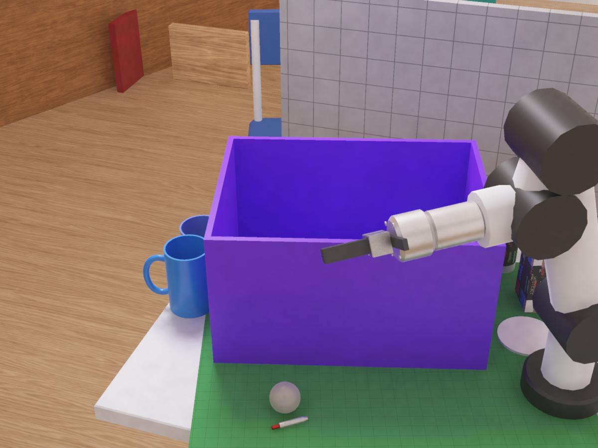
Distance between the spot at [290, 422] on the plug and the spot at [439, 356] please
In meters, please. 0.244
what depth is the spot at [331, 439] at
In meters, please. 1.12
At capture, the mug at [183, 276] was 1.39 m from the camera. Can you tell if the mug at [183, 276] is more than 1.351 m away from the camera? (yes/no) yes
